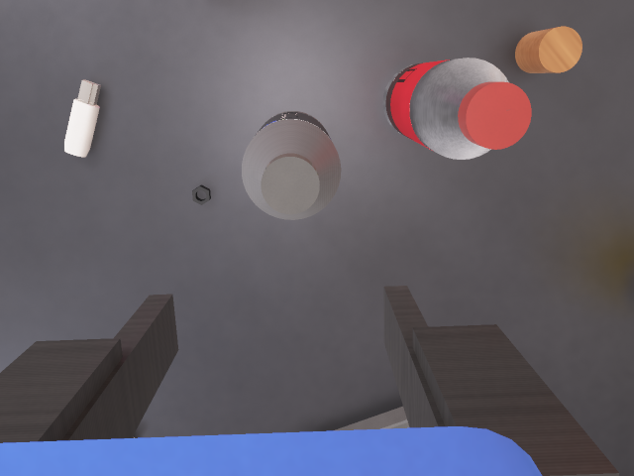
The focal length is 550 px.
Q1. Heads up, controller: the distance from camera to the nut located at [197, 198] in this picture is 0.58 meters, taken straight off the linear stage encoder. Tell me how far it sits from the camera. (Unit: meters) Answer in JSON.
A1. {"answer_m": 0.58}

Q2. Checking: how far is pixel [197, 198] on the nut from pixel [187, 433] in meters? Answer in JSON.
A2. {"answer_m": 0.294}

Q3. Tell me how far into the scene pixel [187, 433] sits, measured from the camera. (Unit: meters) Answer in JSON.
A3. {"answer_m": 0.666}

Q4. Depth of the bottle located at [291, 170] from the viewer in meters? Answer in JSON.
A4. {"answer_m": 0.379}

